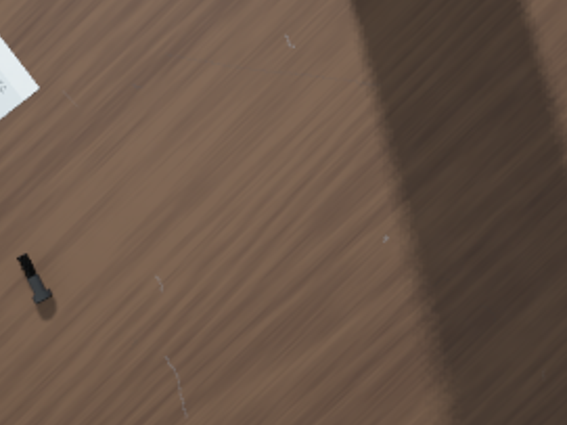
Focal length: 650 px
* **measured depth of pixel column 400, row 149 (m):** 0.26
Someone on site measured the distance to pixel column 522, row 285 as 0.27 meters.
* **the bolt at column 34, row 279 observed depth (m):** 0.24
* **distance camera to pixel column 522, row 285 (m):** 0.27
